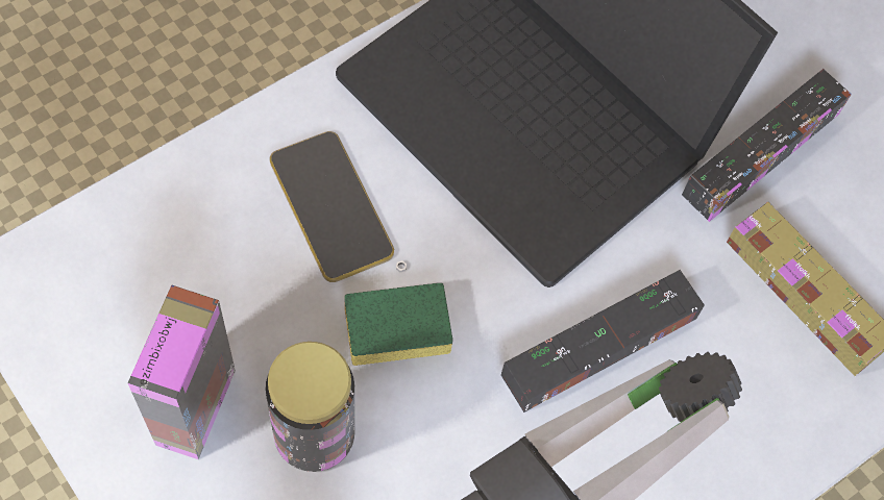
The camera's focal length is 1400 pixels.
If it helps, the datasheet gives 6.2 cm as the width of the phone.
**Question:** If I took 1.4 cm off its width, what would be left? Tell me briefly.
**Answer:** That would be 4.8 cm.

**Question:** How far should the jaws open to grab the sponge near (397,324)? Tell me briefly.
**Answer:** 5.5 cm

